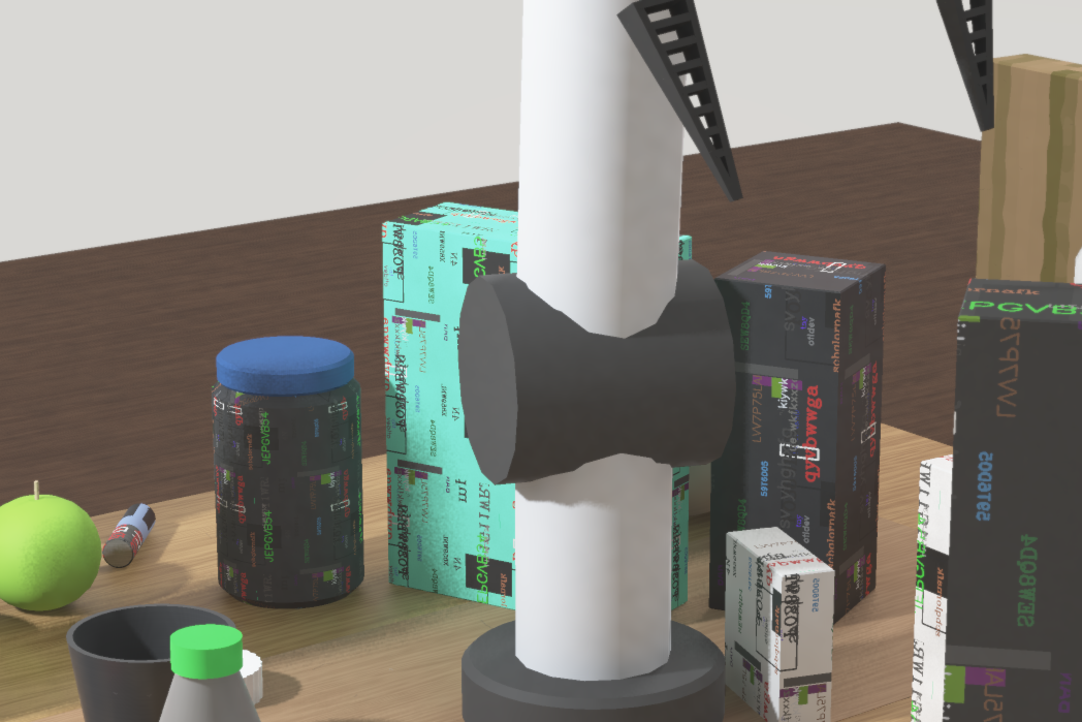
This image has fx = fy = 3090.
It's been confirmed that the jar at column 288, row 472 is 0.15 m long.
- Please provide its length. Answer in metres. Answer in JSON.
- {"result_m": 0.15}
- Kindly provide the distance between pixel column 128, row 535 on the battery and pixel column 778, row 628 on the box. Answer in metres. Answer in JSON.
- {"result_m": 0.44}
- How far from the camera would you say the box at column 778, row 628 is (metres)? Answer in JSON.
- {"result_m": 1.51}
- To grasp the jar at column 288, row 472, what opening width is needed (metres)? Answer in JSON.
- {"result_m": 0.08}
